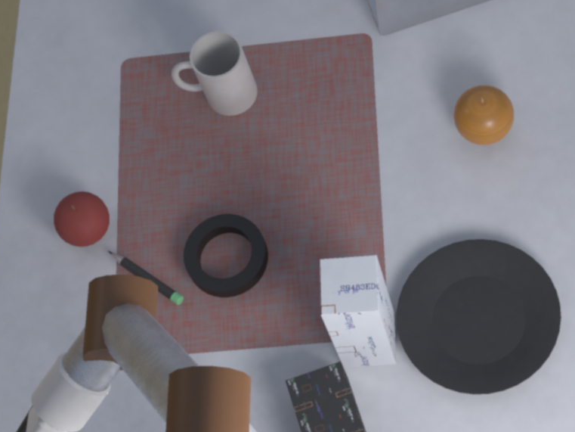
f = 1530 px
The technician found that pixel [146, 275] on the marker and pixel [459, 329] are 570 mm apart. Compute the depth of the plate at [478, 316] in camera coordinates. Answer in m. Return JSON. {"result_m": 2.64}
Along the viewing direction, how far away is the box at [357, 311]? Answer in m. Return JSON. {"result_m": 2.4}
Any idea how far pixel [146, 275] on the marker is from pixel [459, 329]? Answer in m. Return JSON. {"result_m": 0.57}
